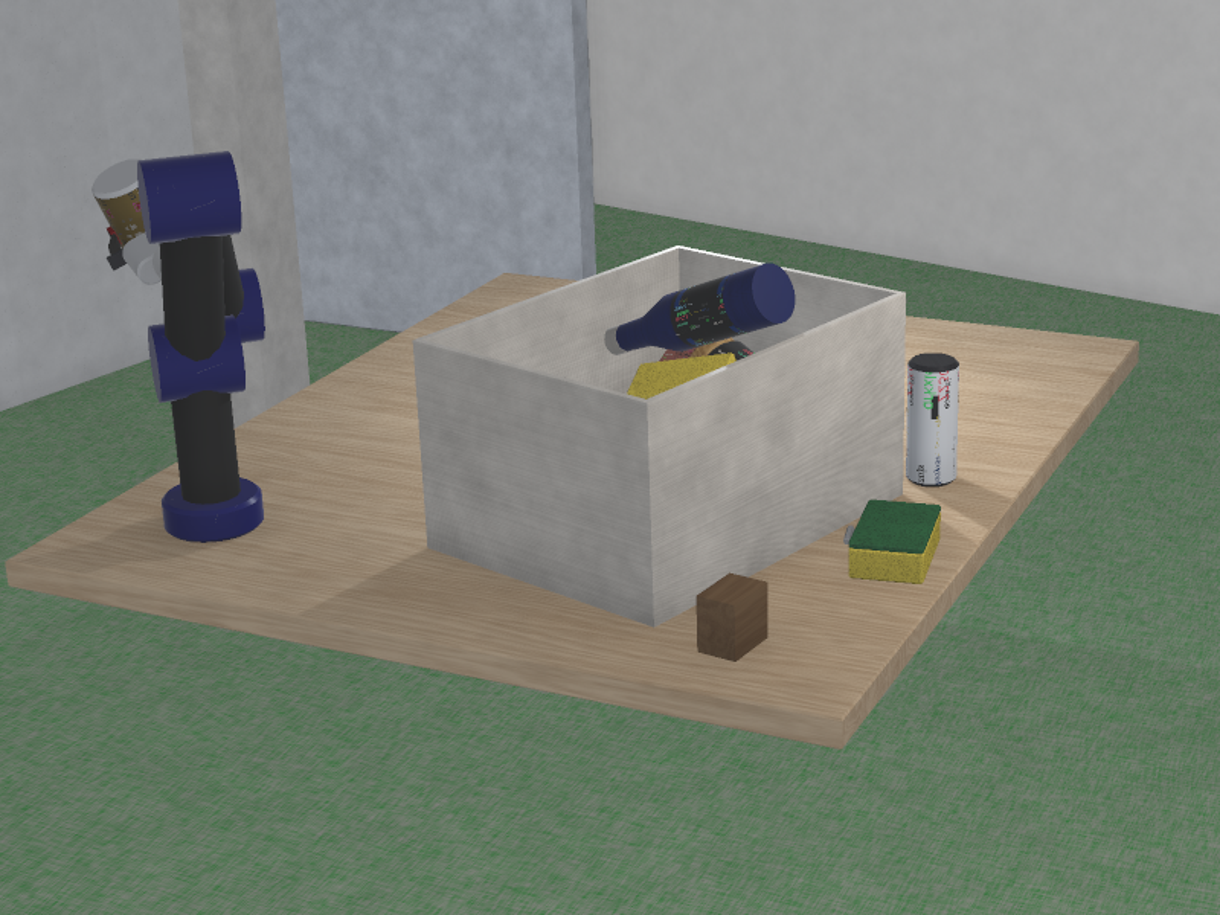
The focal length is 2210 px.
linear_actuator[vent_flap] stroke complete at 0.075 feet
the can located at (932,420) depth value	7.5 feet.
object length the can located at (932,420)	0.5 feet.
